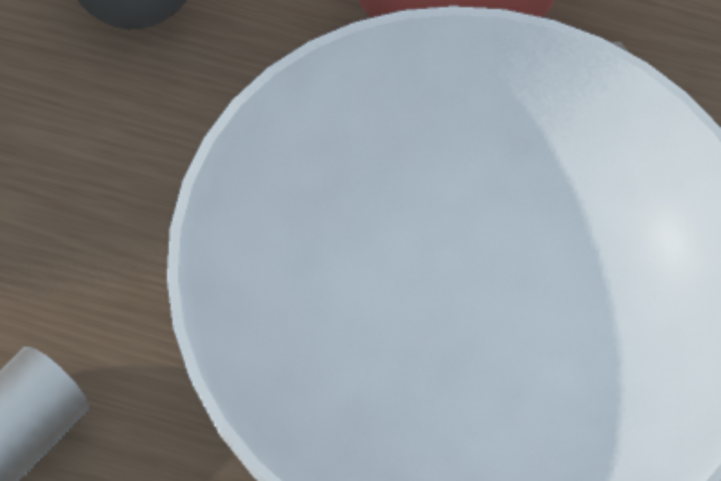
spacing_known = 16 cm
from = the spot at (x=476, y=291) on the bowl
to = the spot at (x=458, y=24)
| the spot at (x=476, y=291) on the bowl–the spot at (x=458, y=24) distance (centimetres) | 16 |
